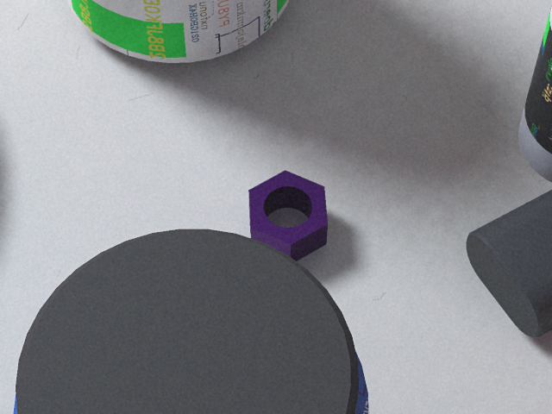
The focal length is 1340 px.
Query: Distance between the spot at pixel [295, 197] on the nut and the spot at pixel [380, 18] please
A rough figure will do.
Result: 9 cm
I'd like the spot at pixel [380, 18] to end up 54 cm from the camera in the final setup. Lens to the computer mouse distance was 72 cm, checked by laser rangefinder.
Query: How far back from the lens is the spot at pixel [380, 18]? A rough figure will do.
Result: 51 cm
